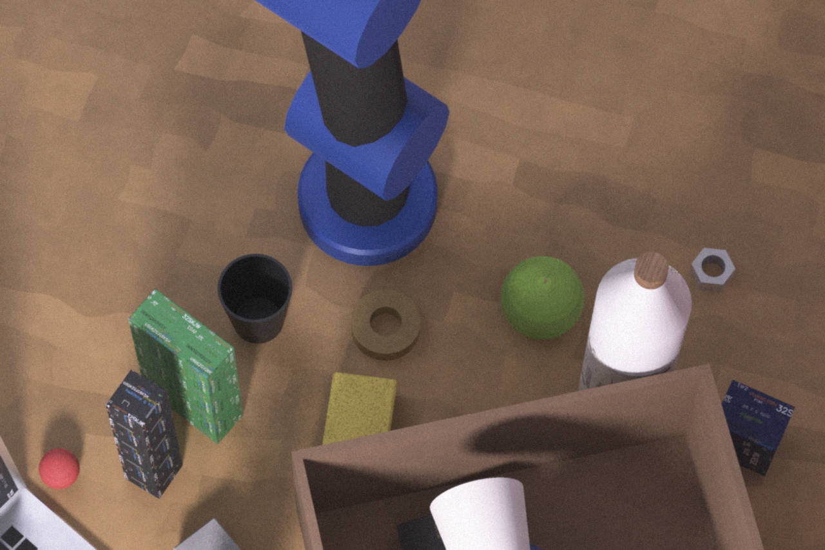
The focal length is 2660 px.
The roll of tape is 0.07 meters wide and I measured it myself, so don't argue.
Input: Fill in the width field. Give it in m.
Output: 0.07 meters.
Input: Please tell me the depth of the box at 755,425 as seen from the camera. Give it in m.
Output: 2.6 meters.
